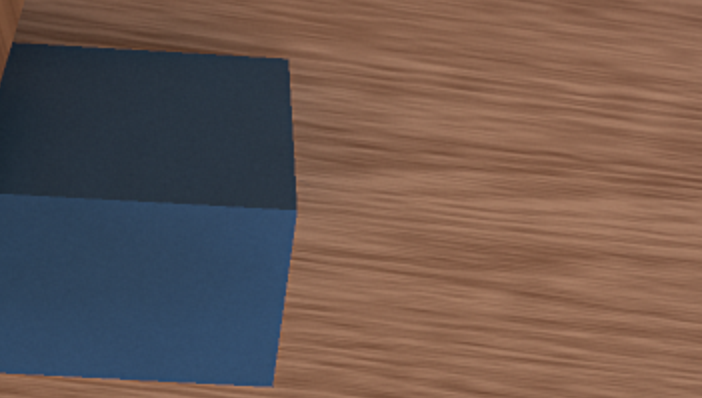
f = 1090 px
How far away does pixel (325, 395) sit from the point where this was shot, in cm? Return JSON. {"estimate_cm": 20.1}
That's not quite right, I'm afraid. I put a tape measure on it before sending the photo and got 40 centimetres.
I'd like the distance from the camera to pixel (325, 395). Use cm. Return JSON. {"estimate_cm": 40}
